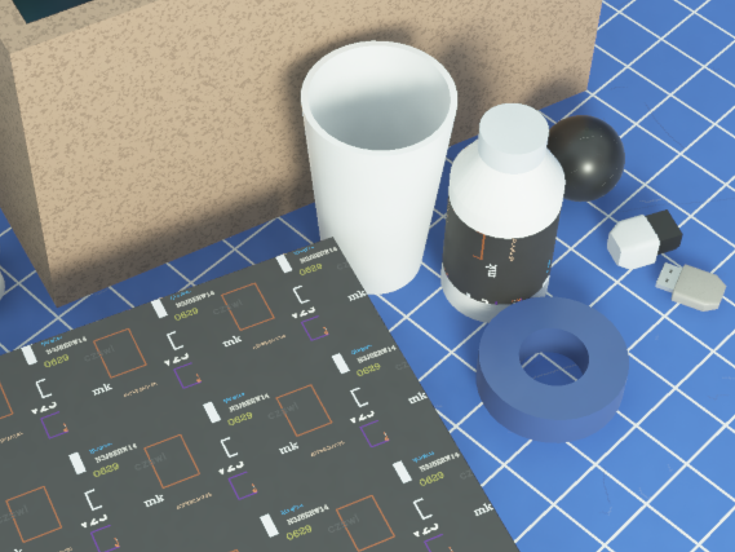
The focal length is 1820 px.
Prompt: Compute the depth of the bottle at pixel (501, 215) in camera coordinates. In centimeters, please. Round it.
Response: about 80 cm

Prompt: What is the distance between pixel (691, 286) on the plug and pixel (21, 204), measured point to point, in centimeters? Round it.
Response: about 32 cm

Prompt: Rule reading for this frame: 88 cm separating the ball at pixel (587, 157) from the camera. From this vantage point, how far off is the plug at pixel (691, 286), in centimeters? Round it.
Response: about 87 cm

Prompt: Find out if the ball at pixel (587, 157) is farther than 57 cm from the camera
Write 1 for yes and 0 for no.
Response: 1

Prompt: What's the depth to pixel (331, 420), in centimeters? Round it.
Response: about 77 cm

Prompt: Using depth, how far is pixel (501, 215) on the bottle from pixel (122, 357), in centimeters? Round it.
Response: about 18 cm

